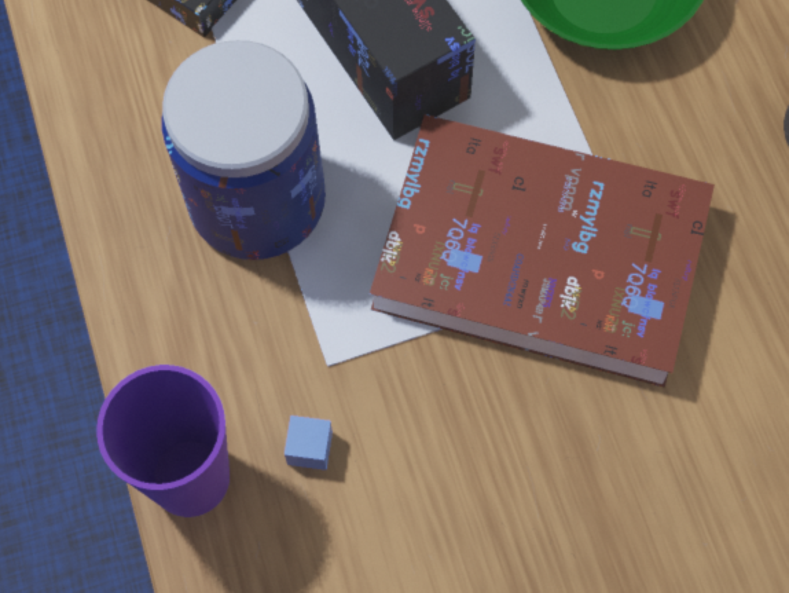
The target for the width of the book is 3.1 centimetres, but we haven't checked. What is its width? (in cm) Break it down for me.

Depth ≈ 90.7 cm
Endpoints: (517, 348), (567, 148)
Span in the image = √((567 − 517)² + (348 − 148)²) = 206 px
Focal length ≈ 1470 px
Real span = depth × span in the image ÷ focal length = 90.7 × 206 ÷ 1470 = 12.7 cm
